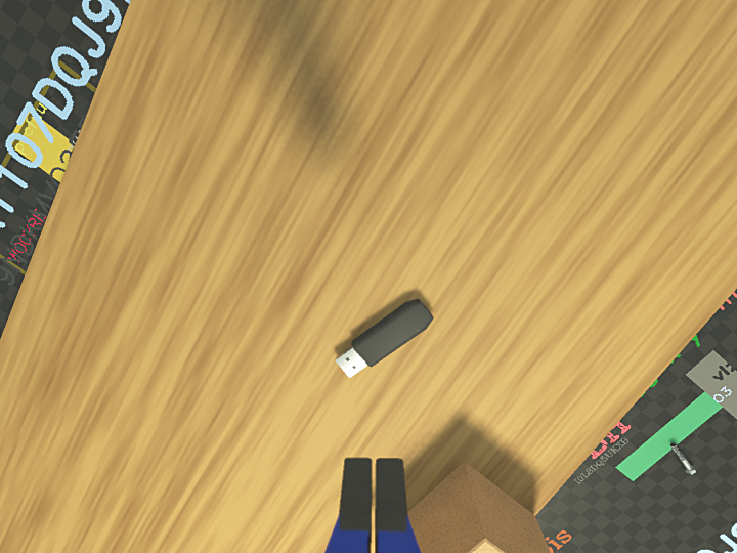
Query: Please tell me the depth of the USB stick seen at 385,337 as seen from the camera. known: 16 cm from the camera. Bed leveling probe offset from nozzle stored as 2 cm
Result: 16 cm
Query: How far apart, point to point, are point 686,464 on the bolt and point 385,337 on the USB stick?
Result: Approx. 13.4 cm
